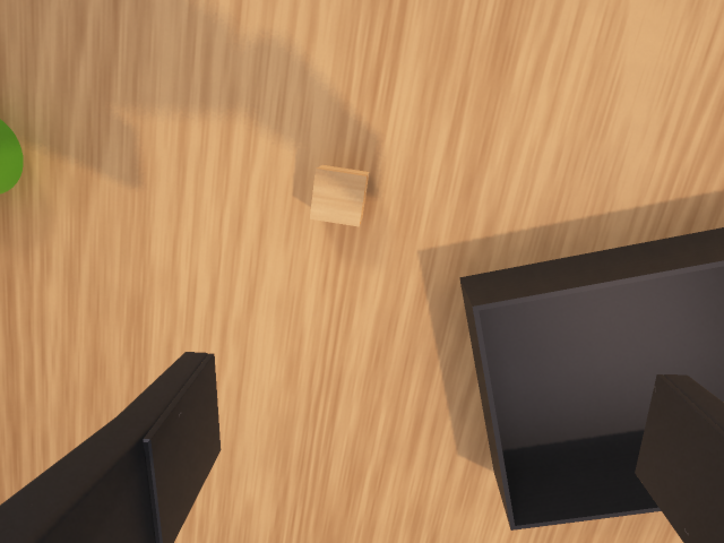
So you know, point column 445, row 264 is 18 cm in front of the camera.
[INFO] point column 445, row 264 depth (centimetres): 18
